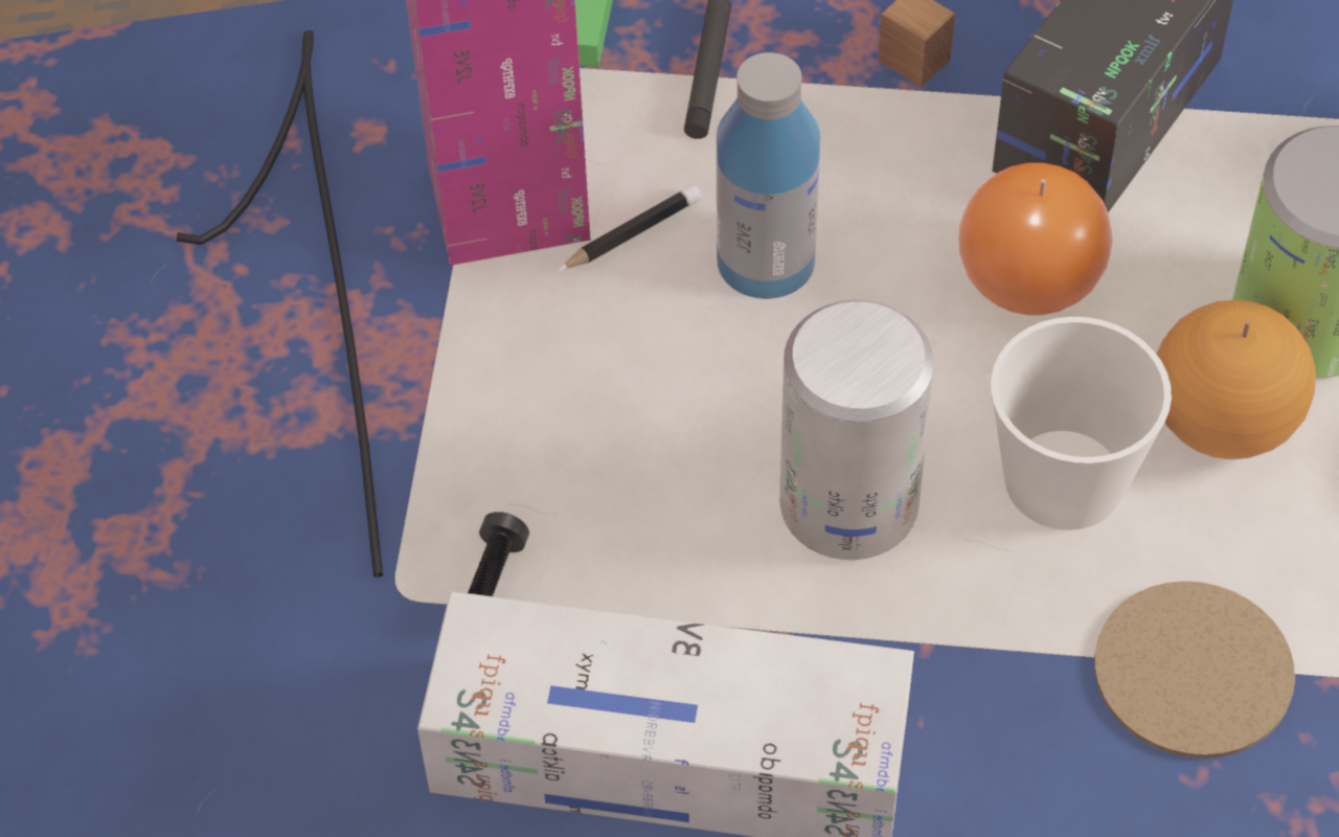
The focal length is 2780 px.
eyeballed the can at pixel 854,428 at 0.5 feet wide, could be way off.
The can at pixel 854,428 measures 0.2 feet across.
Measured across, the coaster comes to 0.3 feet.
